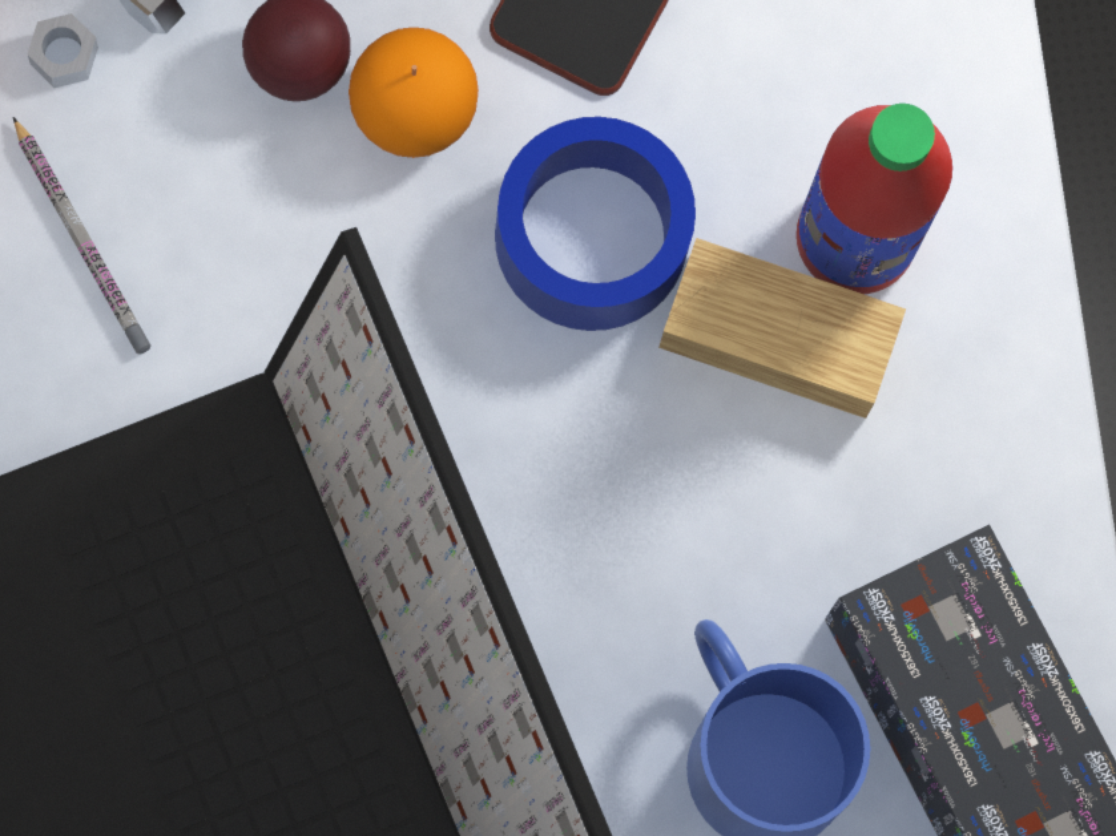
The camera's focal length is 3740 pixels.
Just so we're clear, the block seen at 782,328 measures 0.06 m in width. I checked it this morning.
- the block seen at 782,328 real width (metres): 0.06
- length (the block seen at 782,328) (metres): 0.12
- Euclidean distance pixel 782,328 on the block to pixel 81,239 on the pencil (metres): 0.37
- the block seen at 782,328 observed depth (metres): 1.95
